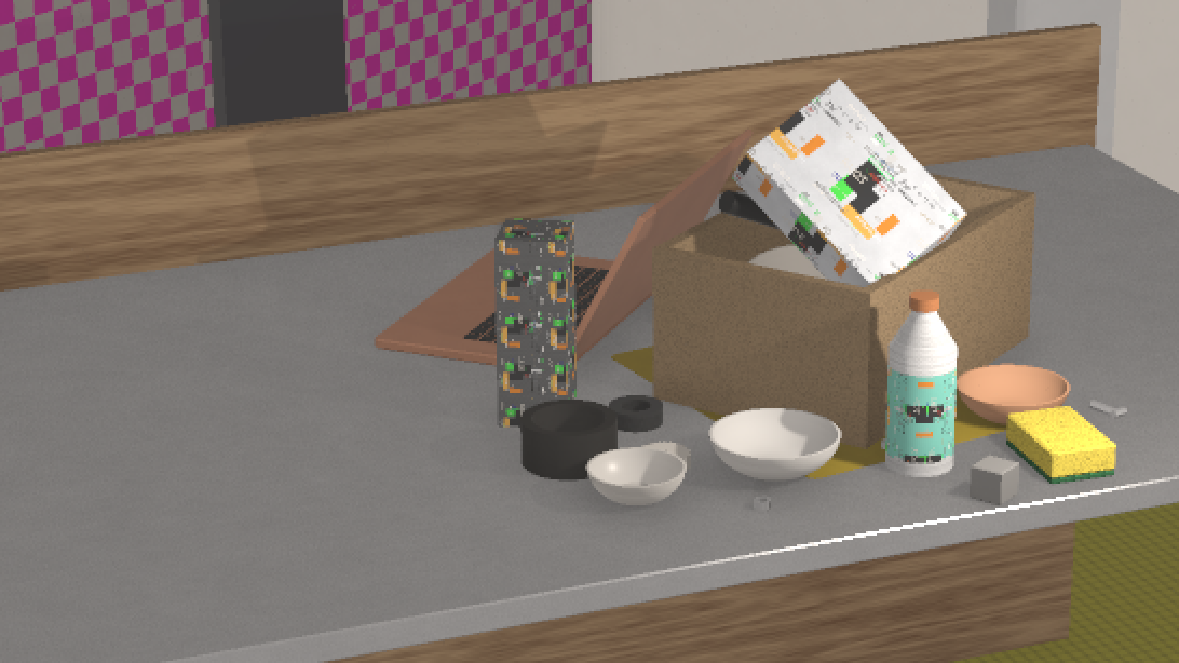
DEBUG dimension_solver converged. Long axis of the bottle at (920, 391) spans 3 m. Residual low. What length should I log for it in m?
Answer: Roughly 0.19 m. The 3 m figure must have the wrong number or unit.
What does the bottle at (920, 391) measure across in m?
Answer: 0.07 m
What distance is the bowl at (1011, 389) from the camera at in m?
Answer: 3.3 m
